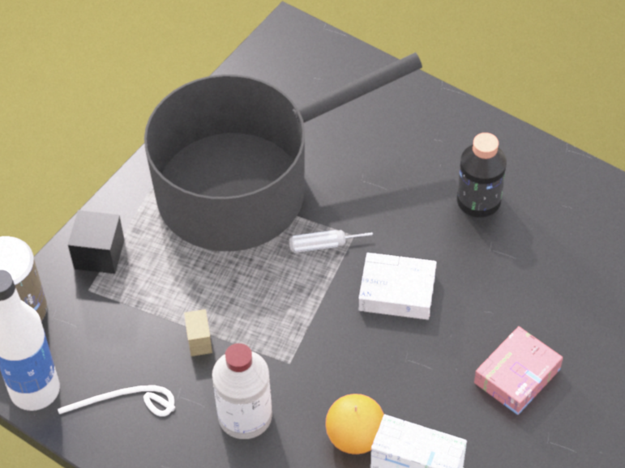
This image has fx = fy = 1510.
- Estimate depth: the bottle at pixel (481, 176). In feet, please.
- 6.1 ft
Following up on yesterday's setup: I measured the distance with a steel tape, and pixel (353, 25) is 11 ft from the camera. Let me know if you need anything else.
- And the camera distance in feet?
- 11 ft
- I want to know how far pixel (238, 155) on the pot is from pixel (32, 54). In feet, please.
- 4.4 ft
